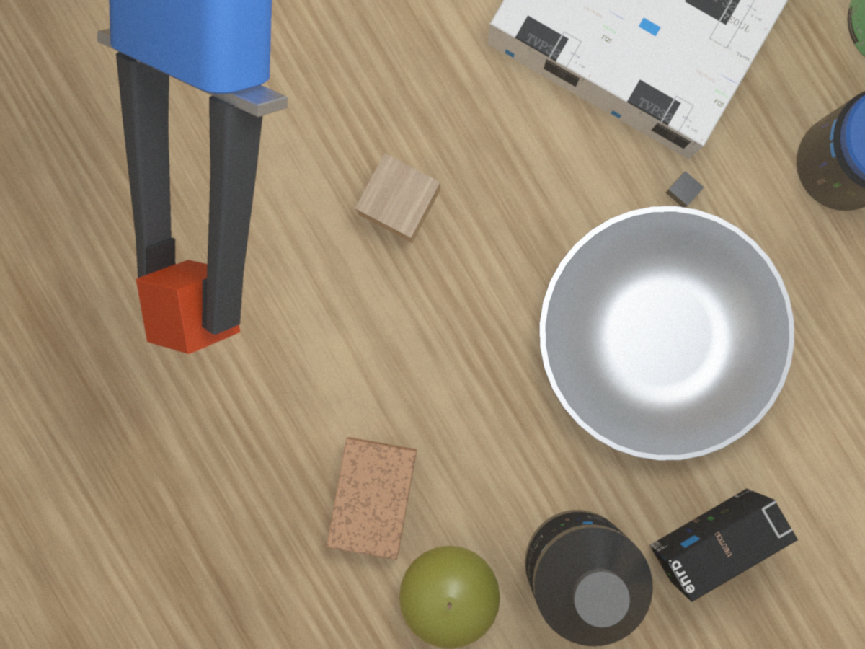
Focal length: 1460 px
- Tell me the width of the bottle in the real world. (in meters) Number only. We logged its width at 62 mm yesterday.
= 0.062
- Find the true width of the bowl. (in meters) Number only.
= 0.148
